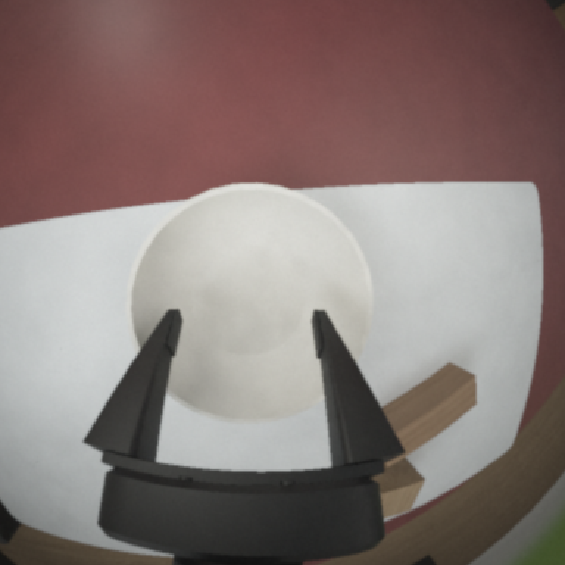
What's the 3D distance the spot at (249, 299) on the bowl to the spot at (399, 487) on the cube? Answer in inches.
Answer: 7.9 inches.
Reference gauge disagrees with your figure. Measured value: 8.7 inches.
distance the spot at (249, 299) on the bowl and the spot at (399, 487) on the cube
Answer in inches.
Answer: 8.7 inches.
